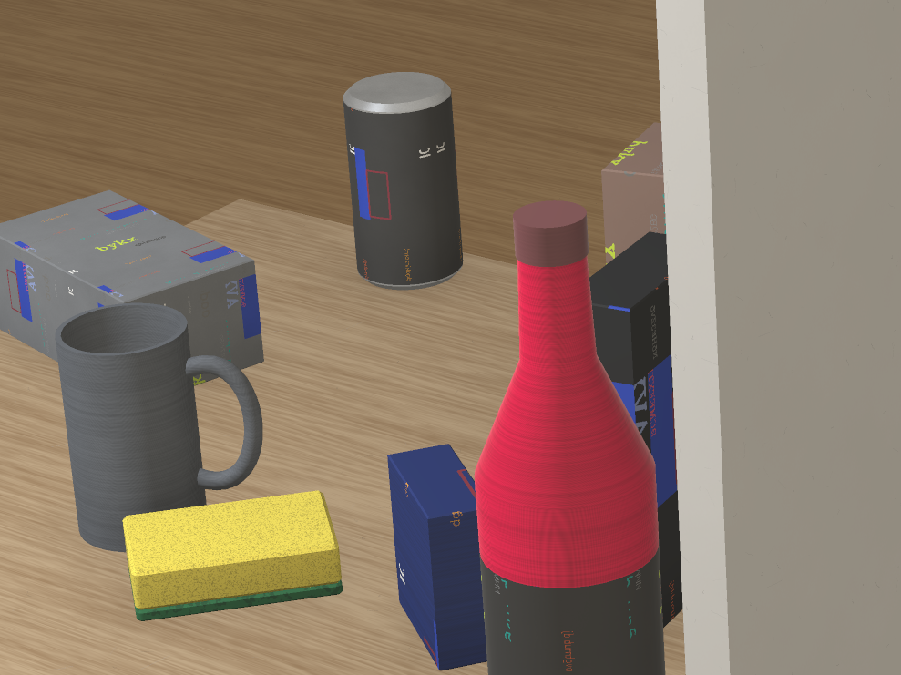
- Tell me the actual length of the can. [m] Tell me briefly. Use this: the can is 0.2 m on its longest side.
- You said it's 0.2 m.
